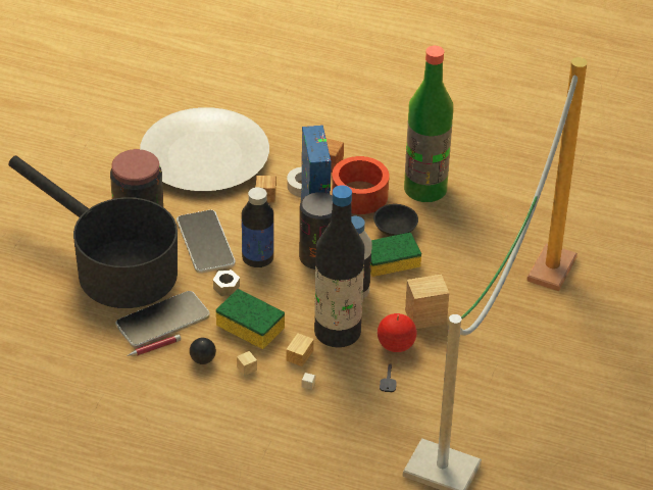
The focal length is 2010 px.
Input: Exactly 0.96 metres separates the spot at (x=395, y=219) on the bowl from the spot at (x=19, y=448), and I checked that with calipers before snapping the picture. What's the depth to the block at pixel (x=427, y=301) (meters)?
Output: 3.94
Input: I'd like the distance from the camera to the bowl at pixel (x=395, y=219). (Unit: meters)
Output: 4.21
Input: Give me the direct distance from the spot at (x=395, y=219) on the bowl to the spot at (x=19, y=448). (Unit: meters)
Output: 0.96
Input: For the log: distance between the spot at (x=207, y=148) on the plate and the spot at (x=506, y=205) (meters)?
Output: 0.66
